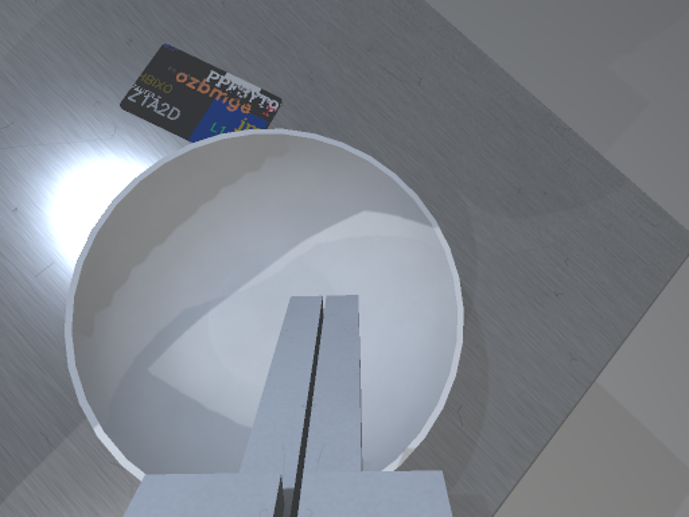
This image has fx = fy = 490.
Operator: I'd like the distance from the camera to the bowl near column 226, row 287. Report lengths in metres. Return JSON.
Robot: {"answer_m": 0.273}
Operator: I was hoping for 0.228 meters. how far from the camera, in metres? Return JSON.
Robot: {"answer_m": 0.273}
